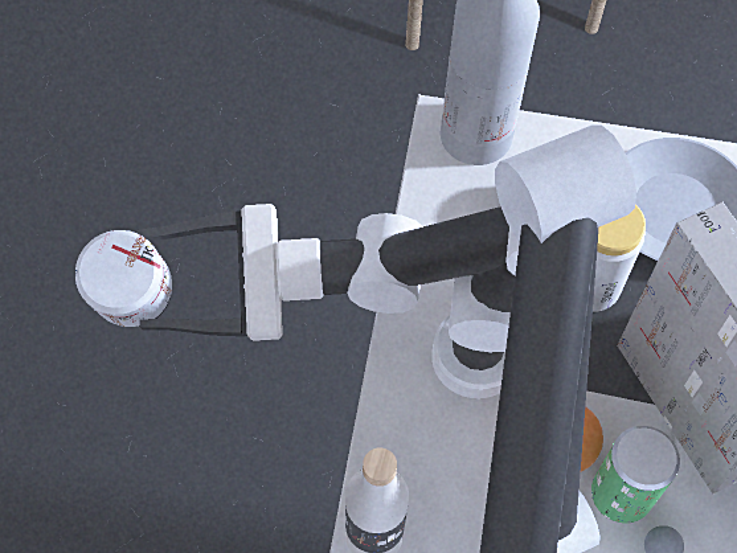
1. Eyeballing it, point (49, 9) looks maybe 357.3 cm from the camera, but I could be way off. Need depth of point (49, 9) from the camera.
Around 269.8 cm.
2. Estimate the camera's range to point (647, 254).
Around 144.8 cm.
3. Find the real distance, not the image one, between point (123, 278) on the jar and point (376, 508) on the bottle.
Around 36.2 cm.
